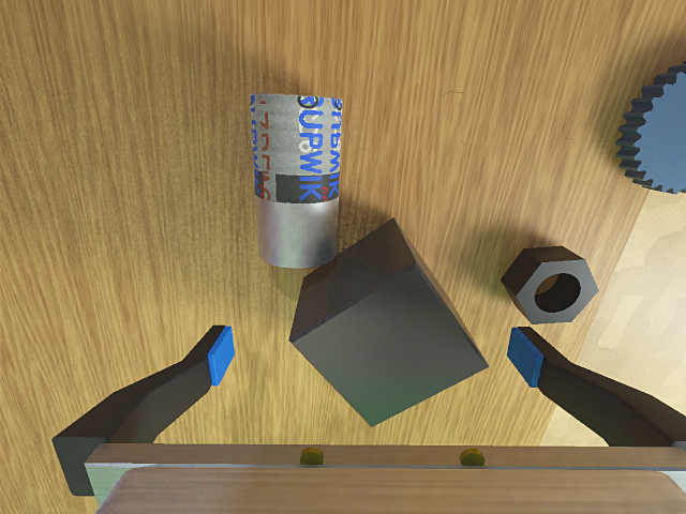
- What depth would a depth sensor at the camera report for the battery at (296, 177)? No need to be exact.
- About 12 cm.
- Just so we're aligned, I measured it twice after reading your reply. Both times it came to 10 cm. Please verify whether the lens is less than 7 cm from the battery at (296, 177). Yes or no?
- No.
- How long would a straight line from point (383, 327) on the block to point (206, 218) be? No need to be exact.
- About 8 cm.
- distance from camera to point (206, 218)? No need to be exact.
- About 13 cm.
